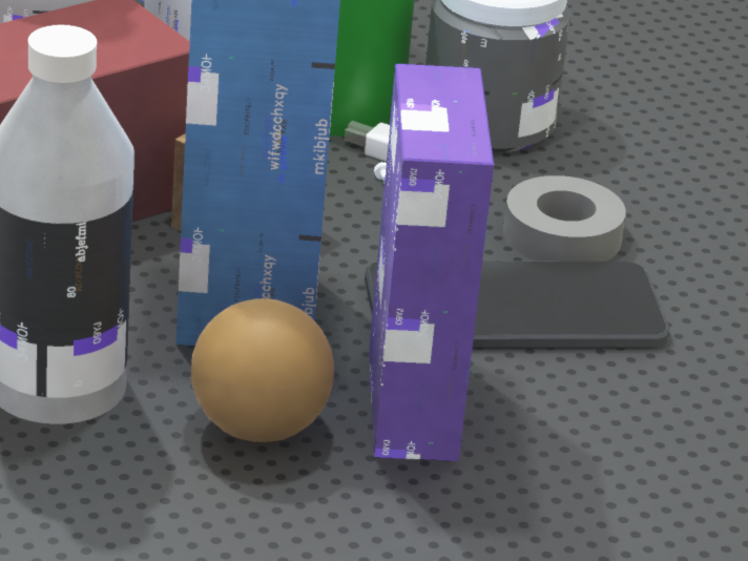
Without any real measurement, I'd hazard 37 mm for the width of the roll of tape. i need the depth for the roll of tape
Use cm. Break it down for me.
Actual size ≈ 6.3 cm
Edges: (504, 218), (624, 218)
Apparent size = 624 − 504 = 120 px
Focal length ≈ 2580 px
Distance from the camera = focal length × actual size ÷ apparent size = 2580 × 6.3 ÷ 120 = 135.4 cm
